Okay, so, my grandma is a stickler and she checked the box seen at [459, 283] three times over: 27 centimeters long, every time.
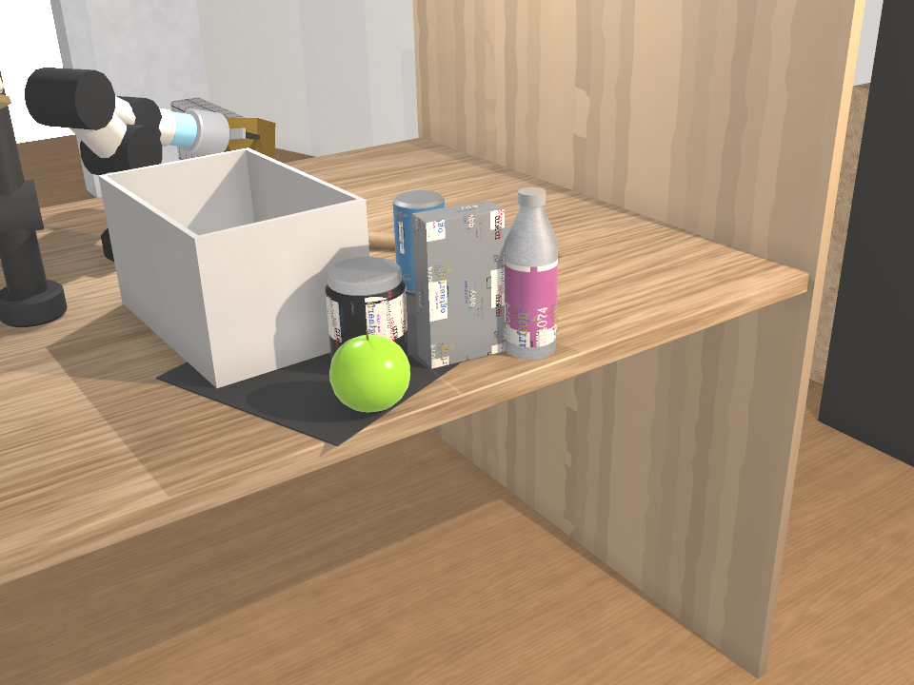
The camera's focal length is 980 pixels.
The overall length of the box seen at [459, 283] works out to 27 centimeters.
